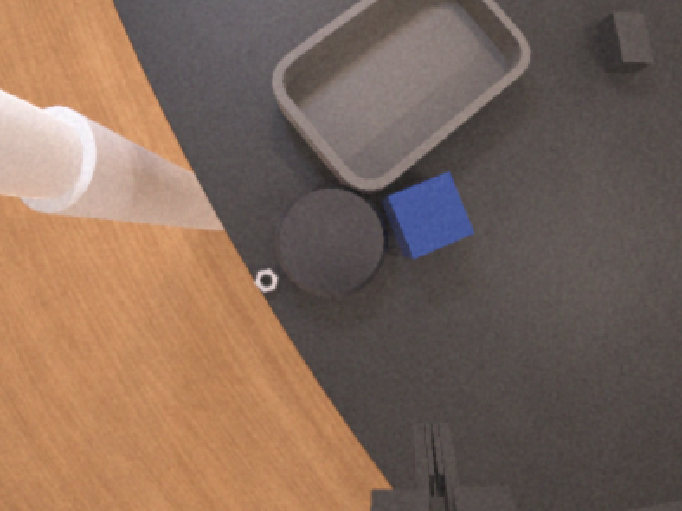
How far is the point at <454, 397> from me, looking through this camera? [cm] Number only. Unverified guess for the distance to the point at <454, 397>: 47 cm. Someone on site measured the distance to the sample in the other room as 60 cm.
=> 43
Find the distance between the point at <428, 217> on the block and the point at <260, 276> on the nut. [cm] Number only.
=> 14
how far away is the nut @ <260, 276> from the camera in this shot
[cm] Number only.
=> 42
